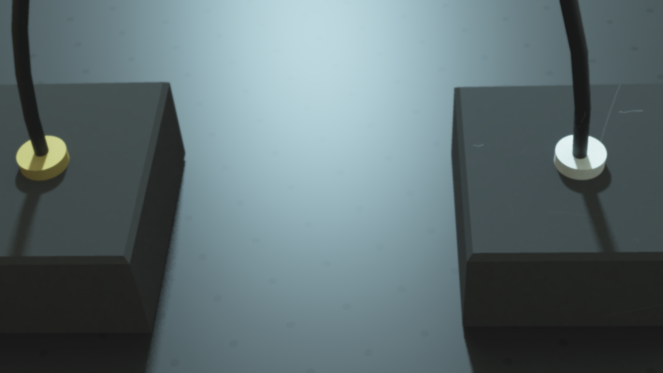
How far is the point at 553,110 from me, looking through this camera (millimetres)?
Roughly 372 millimeters
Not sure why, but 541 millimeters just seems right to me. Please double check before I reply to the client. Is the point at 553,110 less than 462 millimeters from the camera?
Yes
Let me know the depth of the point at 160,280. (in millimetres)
Roughly 375 millimeters
